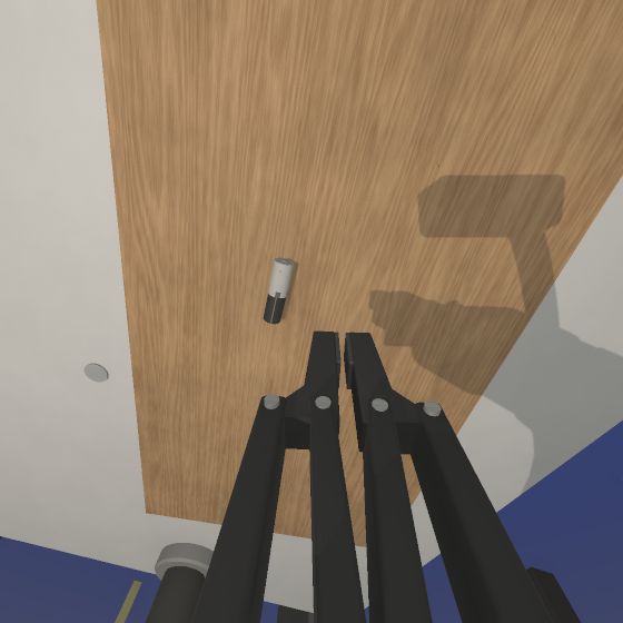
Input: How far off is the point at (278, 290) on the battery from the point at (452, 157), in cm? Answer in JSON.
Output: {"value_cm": 14.4}
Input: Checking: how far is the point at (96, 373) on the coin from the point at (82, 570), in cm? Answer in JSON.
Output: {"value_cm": 252.6}
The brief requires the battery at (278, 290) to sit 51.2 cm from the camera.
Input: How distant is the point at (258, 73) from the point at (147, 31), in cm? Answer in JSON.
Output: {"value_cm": 6.4}
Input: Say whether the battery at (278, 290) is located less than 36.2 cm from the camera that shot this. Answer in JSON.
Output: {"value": true}
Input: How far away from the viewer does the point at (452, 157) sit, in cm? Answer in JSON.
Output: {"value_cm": 17.9}
